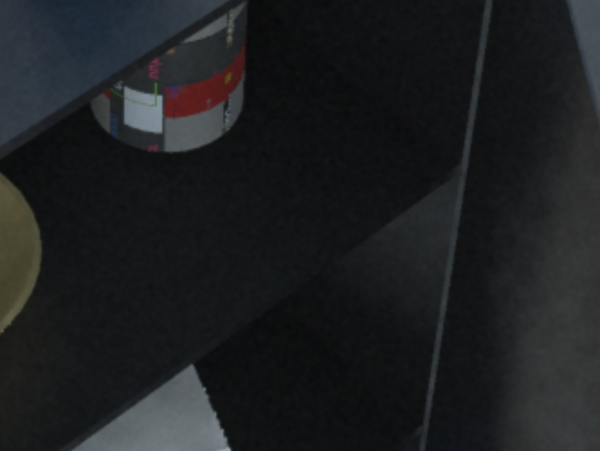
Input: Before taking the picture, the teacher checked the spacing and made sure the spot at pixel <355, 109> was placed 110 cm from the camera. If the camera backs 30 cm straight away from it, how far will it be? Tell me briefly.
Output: Going by the figure you gave, it's 140 cm.
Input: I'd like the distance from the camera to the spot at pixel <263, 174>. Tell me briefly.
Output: That's 107.3 cm.
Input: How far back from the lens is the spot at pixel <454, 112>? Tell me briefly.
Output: 106.6 cm.
